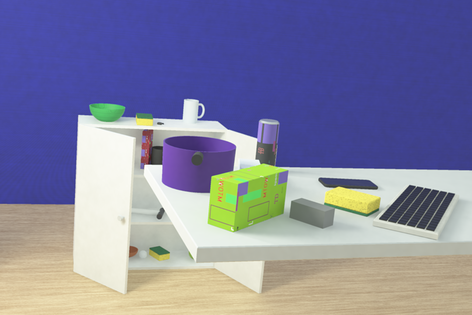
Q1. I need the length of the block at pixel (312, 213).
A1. 9 cm.

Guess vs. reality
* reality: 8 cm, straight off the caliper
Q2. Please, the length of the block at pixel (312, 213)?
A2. 8 cm.

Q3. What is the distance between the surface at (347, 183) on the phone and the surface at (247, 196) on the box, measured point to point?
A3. 42 cm.

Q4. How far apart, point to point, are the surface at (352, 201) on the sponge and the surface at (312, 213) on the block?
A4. 13 cm.

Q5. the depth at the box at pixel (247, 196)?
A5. 108 cm.

